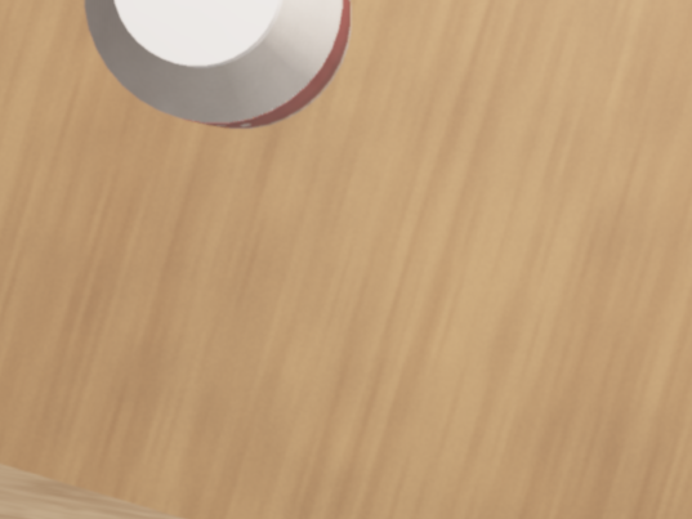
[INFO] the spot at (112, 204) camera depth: 79.6cm.
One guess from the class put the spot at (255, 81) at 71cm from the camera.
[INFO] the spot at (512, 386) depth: 79.5cm.
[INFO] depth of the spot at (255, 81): 67.8cm.
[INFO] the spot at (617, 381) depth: 79.4cm.
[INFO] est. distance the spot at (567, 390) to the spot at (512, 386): 1.2cm.
